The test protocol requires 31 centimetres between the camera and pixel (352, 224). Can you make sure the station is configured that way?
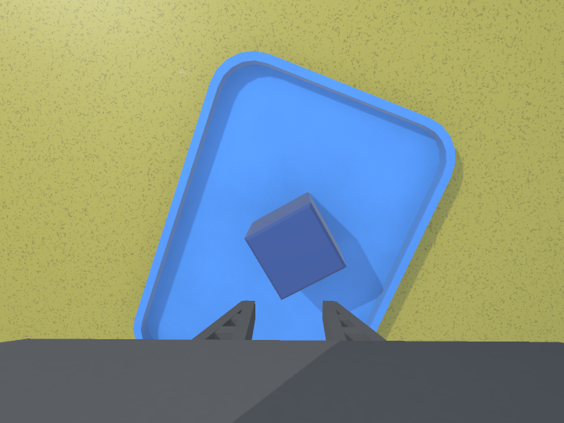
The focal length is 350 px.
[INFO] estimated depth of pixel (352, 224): 21 centimetres
